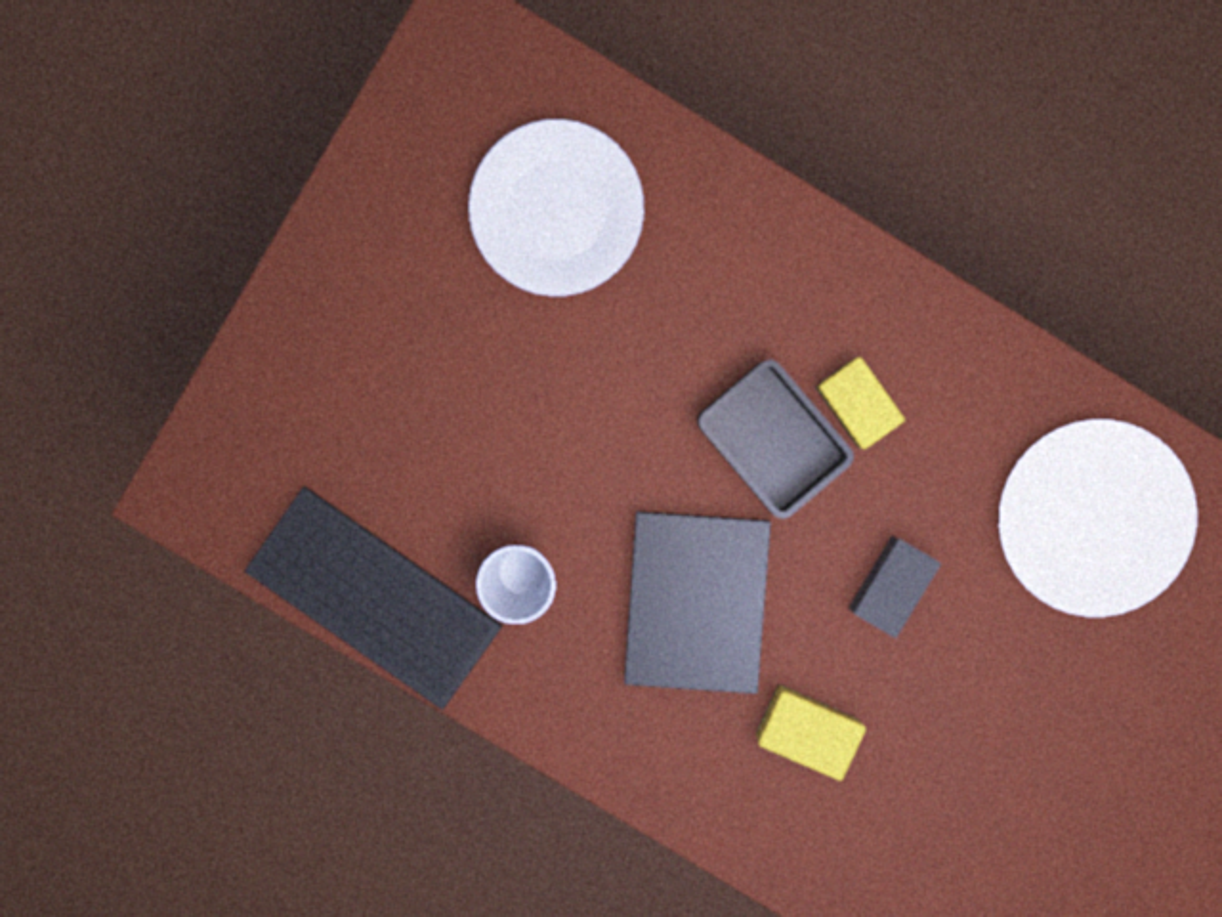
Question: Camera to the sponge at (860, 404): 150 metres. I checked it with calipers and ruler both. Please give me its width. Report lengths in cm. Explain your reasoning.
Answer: 150 metres can't be right, so I'll go by the picture.
Depth ≈ 138.7 cm
Edges: (838, 418), (880, 388)
Size in pixels = √((880 − 838)² + (418 − 388)²) = 52 px
Focal length ≈ 1150 px
Actual size = depth × size in pixels ÷ focal length = 138.7 × 52 ÷ 1150 = 6.3 cm
